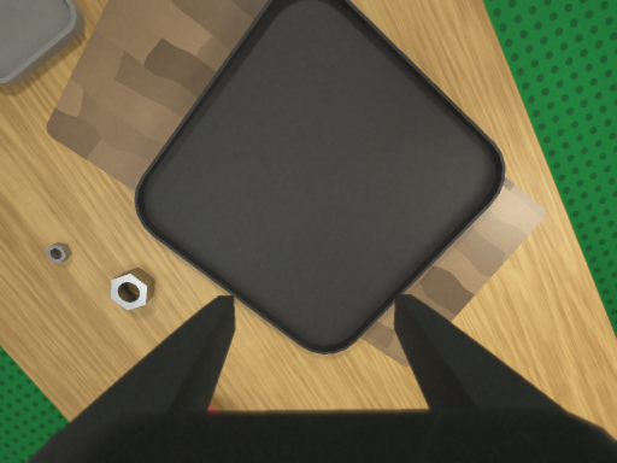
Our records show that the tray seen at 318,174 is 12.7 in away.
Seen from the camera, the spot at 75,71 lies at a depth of 11.9 in.
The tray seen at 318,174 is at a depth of 12.7 in.
